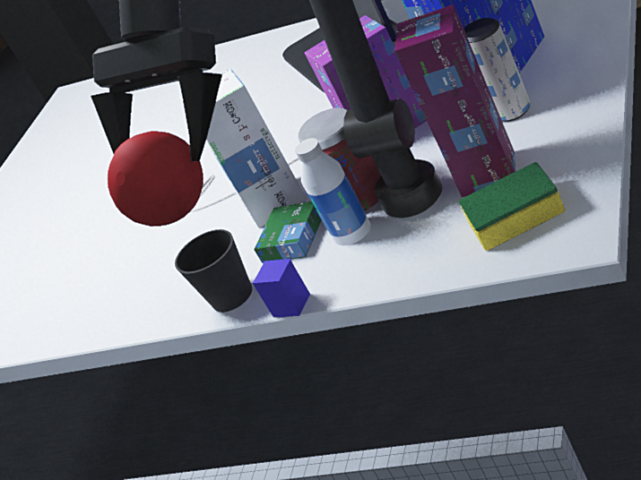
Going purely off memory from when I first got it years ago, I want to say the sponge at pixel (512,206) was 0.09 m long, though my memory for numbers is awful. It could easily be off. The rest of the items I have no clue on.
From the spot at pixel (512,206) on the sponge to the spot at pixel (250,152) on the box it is 0.38 m.
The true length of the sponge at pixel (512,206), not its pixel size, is 0.1 m.
